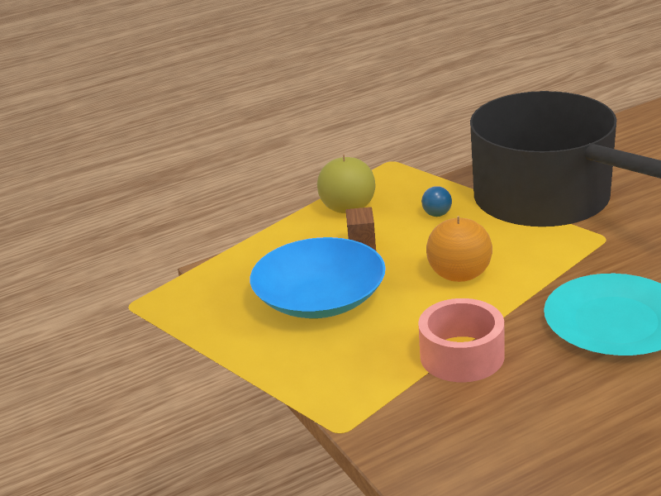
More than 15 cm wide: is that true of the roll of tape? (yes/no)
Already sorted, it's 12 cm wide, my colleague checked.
no
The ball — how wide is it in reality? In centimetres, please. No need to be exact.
5 cm
